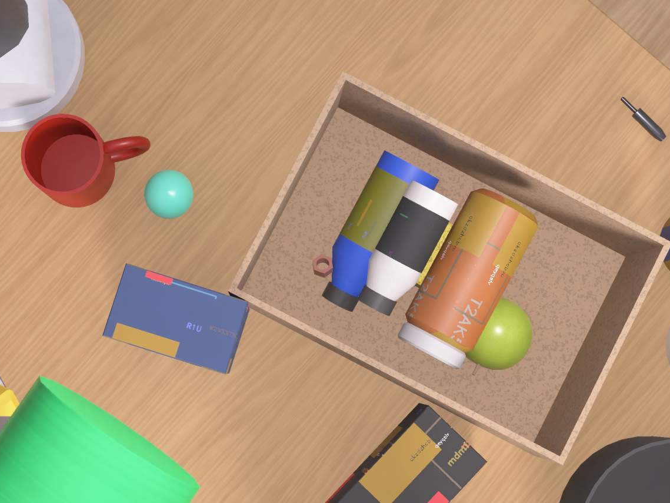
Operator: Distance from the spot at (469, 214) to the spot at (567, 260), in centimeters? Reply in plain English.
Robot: That's roughly 15.4 cm.
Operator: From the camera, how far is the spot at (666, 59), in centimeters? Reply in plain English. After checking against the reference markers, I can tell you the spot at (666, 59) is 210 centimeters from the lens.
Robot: It's 210 cm.
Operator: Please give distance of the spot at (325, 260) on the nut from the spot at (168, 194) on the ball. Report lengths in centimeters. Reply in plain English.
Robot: I get 14.6 cm.
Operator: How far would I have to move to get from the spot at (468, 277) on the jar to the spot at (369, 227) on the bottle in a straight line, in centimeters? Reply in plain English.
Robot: I get 9.7 cm.
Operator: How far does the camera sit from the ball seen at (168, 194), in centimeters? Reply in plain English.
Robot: The camera is 116.4 cm from the ball seen at (168, 194).
